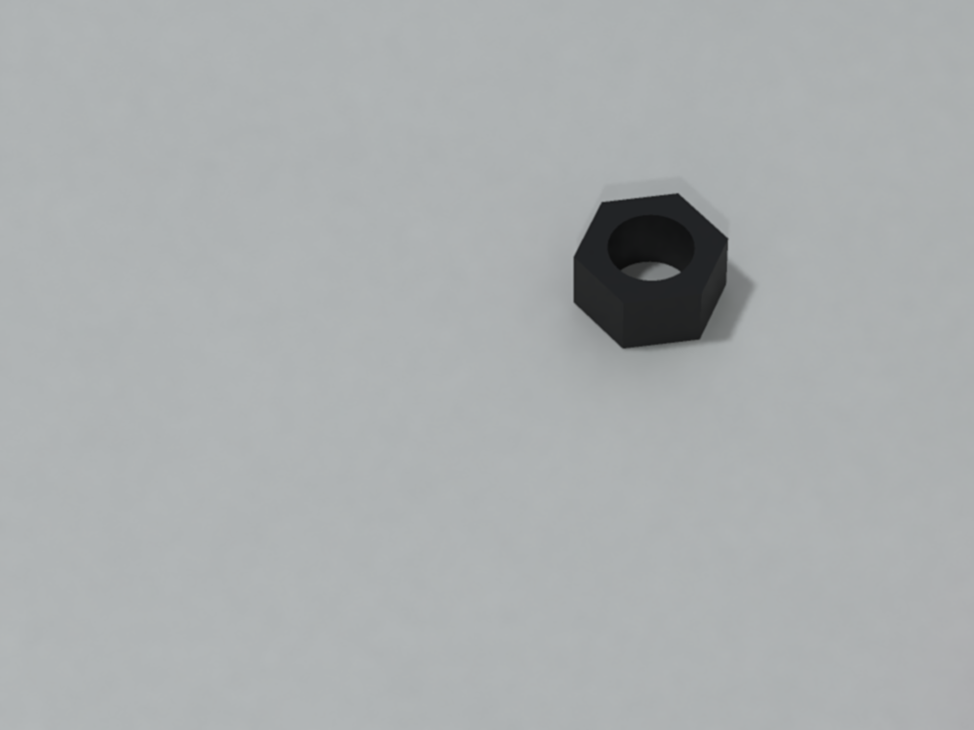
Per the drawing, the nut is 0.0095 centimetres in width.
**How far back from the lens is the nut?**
77.9 centimetres.

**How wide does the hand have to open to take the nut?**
That 0.0095 centimetres doesn't fit this picture. I'd estimate 2.9 centimetres.

